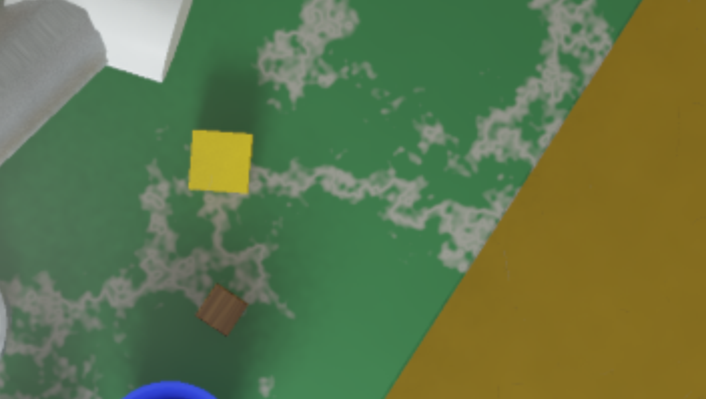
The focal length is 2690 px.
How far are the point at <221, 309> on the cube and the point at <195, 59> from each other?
15.1 centimeters

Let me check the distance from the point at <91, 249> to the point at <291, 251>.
12 centimeters

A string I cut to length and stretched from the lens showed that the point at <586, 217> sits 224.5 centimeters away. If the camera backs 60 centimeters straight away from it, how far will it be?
284.5 centimeters

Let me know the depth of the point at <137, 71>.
118.2 centimeters

